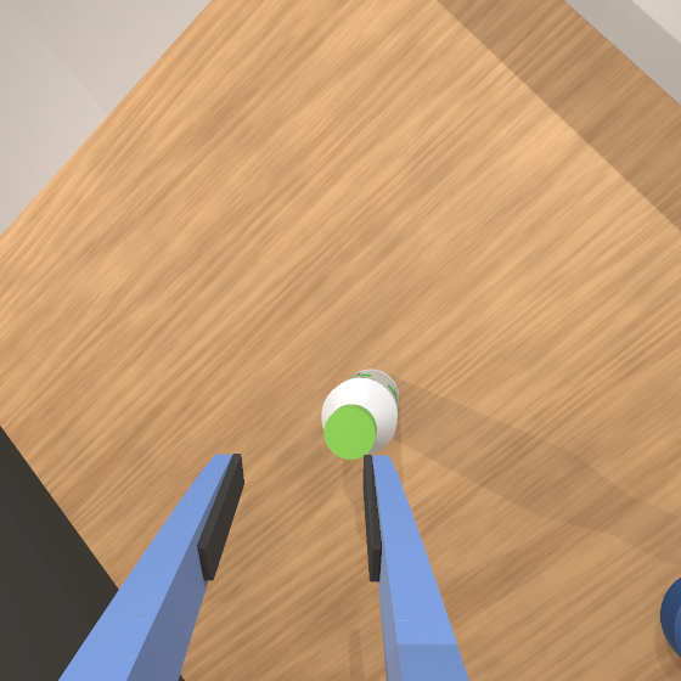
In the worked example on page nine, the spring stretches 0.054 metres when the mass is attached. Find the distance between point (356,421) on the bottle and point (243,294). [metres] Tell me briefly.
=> Just about 0.219 metres.
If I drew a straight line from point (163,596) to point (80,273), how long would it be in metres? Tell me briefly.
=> Roughly 0.452 metres.
